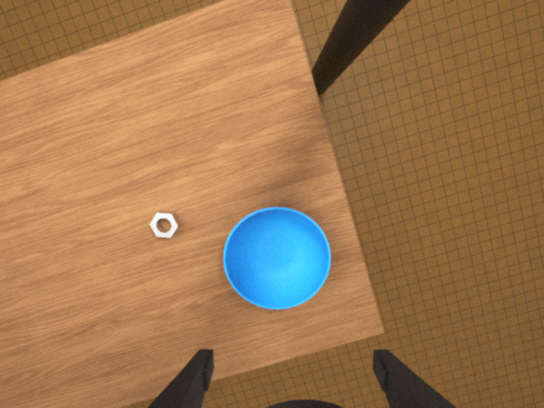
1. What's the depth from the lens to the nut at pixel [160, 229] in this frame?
49.6 centimeters
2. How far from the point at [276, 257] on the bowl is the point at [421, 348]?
137.9 centimeters
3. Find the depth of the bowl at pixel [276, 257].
51.3 centimeters
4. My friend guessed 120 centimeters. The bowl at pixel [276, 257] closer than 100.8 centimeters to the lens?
Yes
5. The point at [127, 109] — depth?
47.5 centimeters
